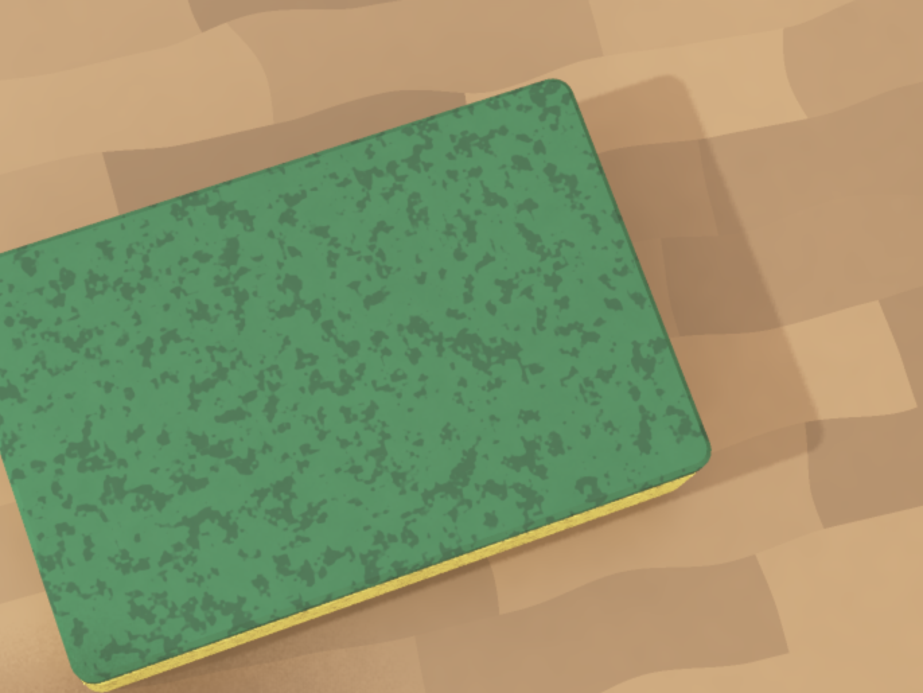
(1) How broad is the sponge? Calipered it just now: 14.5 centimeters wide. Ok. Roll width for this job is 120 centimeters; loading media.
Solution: 14.5 centimeters
